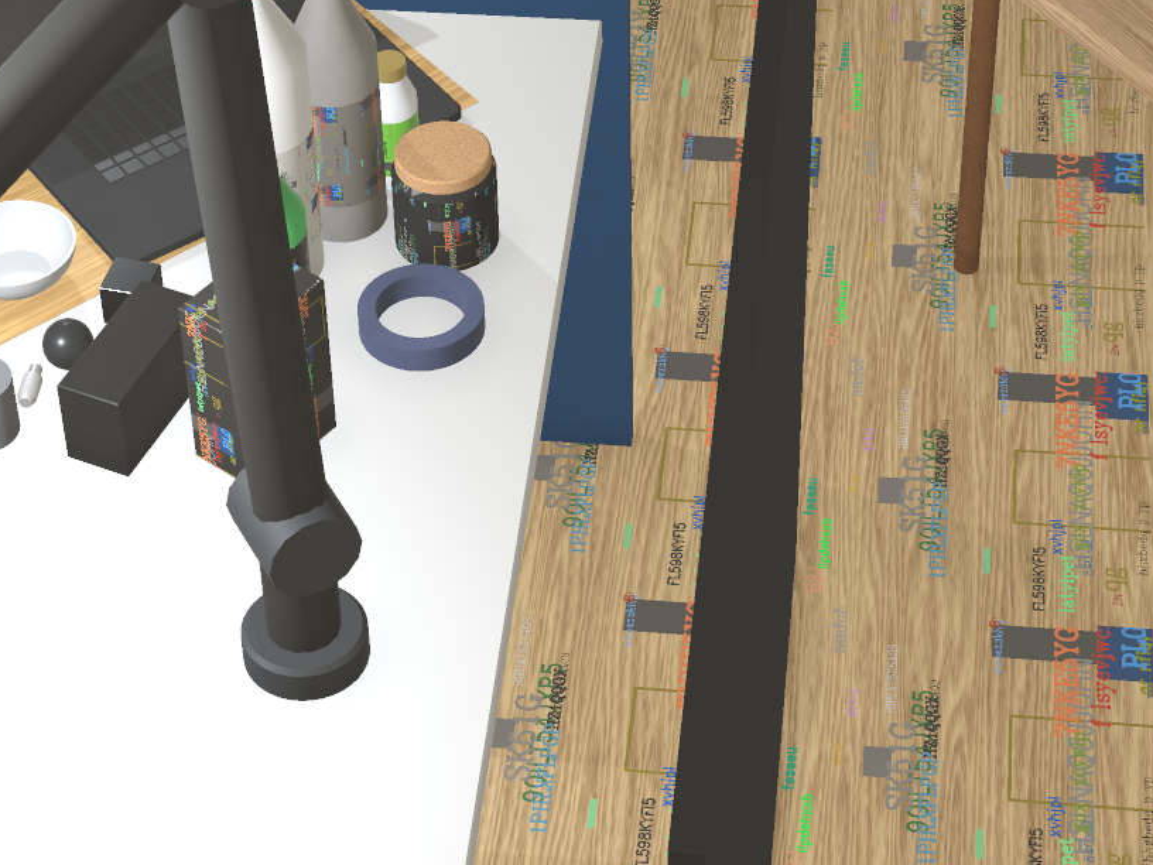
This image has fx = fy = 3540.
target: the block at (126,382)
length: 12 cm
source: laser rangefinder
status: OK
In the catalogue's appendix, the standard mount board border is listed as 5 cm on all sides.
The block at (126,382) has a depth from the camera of 239 cm.
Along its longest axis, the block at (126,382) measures 12 cm.
